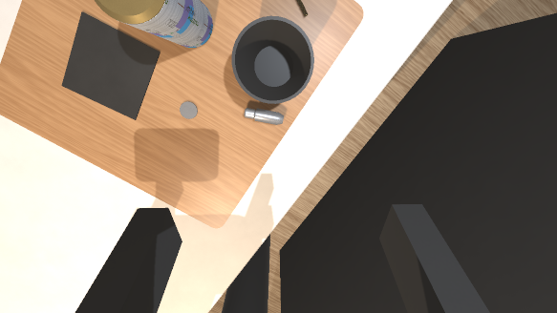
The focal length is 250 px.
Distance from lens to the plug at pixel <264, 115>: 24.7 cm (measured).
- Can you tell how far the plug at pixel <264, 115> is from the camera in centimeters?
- 24.7 cm
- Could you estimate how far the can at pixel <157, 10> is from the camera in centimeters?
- 13.7 cm
